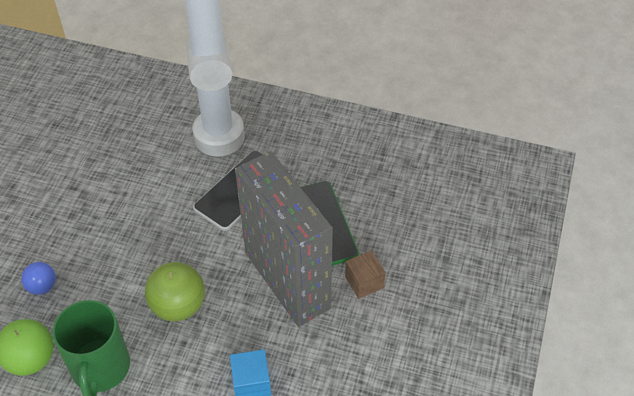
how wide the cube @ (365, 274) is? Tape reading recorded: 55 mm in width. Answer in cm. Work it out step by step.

True span = 5.5 cm (given)
Answer: 5.5 cm
